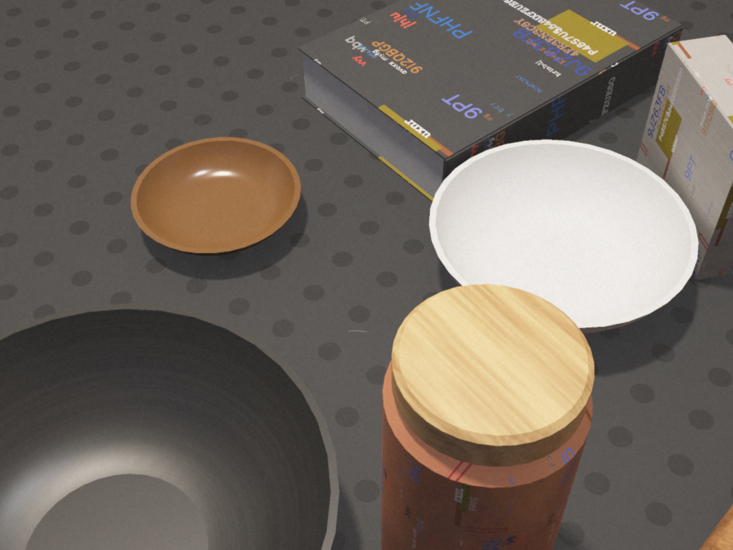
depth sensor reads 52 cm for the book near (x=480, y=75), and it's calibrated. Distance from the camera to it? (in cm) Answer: 52 centimeters
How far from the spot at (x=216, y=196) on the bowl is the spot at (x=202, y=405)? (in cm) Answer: 14.7 centimeters
